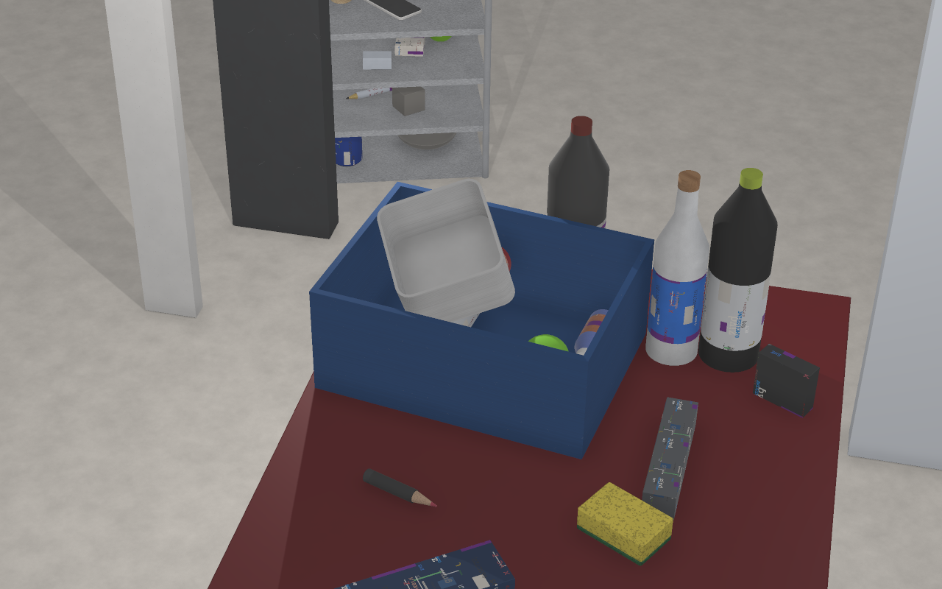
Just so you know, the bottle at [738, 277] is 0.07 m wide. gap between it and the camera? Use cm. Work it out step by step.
Physical span ≈ 7.0 cm (your figure)
Edge pixels: (708, 265), (770, 274)
Span in pixels = √((770 - 708)² + (274 - 265)²) = 63 px
Focal length ≈ 1670 px
Distance = focal length × physical span / span in pixels = 1670 × 7.0 / 63 = 185.6 cm
